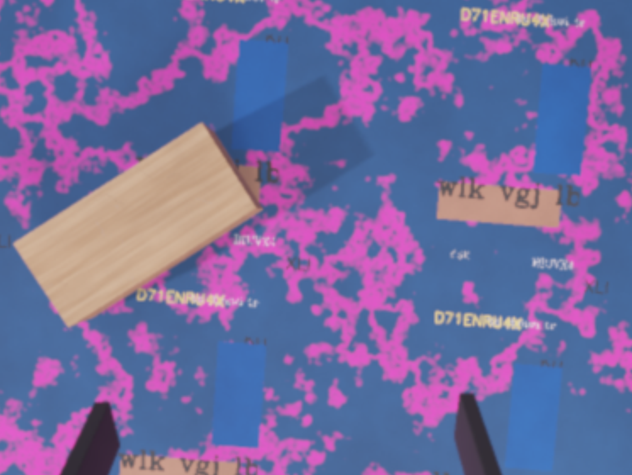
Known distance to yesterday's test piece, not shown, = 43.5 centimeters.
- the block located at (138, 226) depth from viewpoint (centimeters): 28
